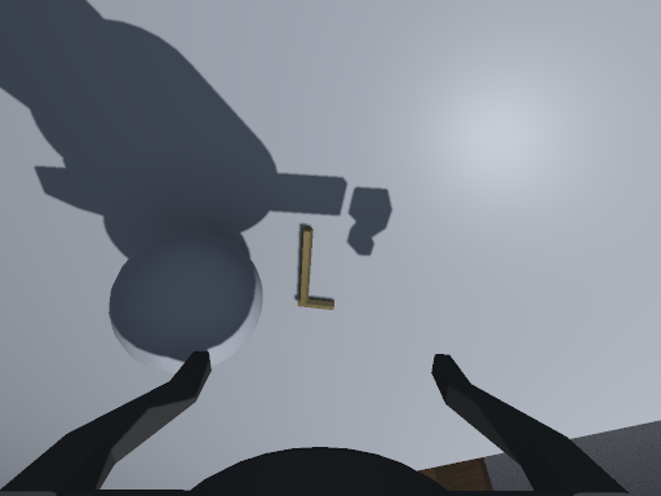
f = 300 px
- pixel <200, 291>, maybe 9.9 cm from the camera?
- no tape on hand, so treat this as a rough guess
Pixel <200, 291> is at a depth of 11.9 cm.
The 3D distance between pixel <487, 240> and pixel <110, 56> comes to 18.5 cm.
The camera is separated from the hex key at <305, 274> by 17 cm.
